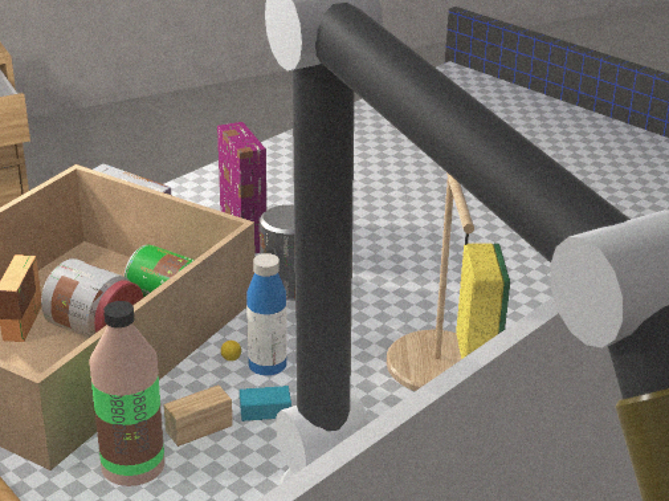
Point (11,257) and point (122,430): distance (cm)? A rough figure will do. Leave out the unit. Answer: 44
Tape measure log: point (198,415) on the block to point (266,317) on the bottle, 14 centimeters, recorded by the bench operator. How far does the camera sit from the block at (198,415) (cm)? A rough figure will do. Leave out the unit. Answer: 125
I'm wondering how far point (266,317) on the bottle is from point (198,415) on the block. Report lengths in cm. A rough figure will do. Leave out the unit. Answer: 14
